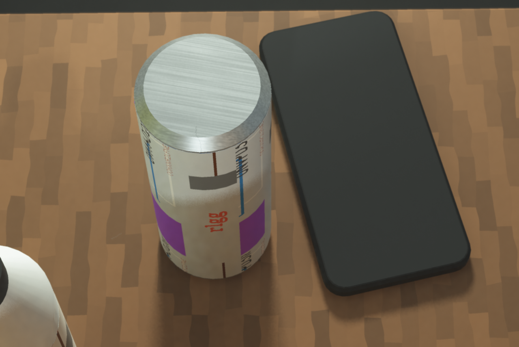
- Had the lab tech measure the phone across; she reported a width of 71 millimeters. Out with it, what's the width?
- 71 millimeters
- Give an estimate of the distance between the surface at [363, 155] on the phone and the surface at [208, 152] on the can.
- Around 153 millimeters
